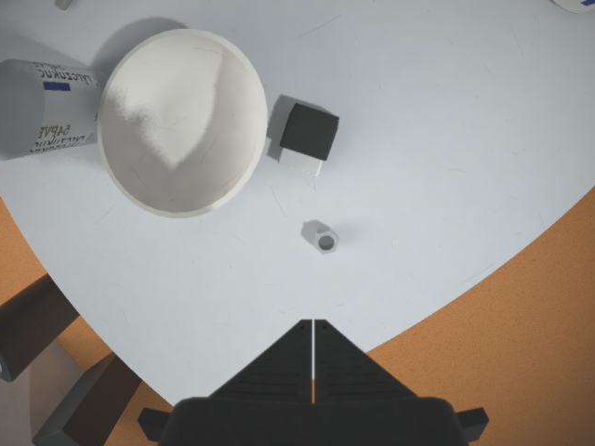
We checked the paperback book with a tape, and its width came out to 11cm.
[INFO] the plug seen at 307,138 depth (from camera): 15.3cm
